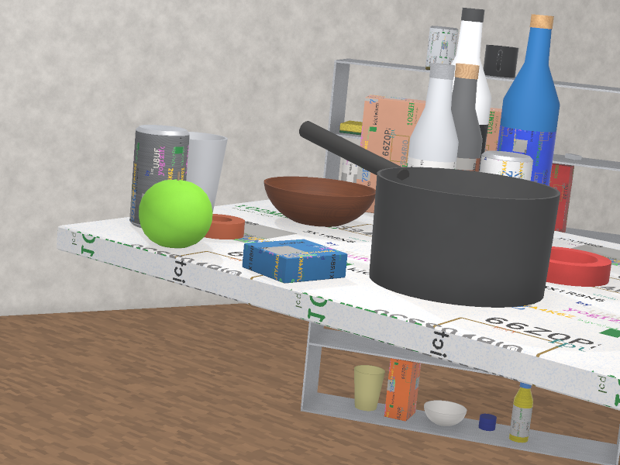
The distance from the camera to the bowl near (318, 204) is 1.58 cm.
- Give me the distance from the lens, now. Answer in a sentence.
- Roughly 1.58 meters. The 1.58 cm figure must have the wrong number or unit.
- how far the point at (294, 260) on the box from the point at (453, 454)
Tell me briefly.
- Just about 1.95 meters.
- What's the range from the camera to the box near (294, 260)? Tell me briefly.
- 1.3 meters from the camera.
